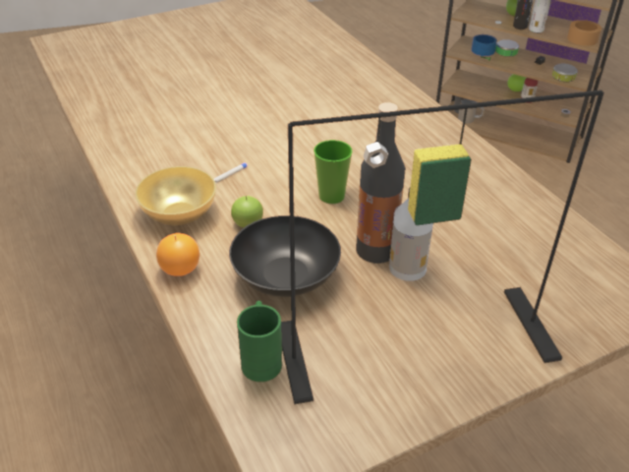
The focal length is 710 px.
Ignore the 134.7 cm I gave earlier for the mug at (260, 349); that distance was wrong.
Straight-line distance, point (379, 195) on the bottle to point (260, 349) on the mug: 33.7 cm.
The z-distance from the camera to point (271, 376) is 108.7 cm.
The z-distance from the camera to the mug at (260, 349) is 104 cm.
